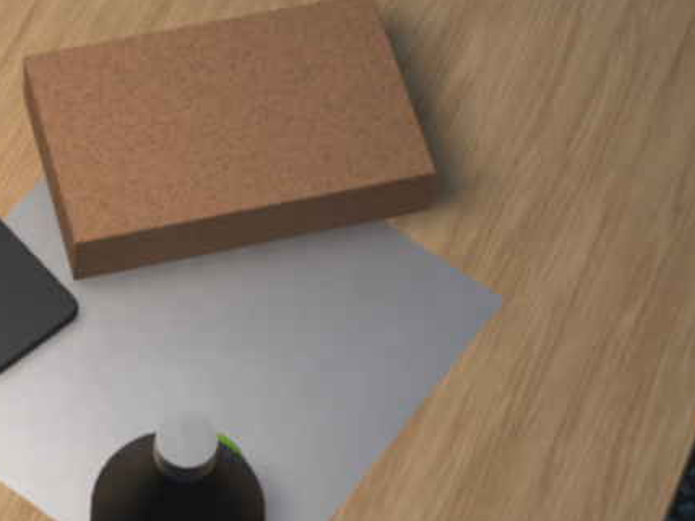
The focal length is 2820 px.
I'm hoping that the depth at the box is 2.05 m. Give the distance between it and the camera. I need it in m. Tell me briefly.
Close to 1.75 m.
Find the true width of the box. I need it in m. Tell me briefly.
0.15 m wide.
